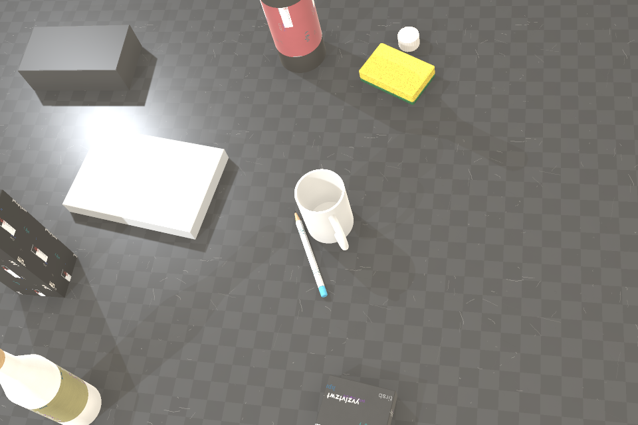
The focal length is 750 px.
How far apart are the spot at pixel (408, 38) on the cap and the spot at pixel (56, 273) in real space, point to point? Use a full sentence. The 3D distance between the spot at pixel (408, 38) on the cap and the spot at pixel (56, 273) comes to 63.2 centimeters.
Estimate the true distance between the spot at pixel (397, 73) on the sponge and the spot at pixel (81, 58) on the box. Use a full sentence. Taking depth into account, the spot at pixel (397, 73) on the sponge and the spot at pixel (81, 58) on the box are 51.3 centimeters apart.
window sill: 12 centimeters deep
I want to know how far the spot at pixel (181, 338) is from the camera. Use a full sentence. The distance from the camera to the spot at pixel (181, 338) is 102.4 centimeters.
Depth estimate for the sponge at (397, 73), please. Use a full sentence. The range from the camera to the sponge at (397, 73) is 113.6 centimeters.
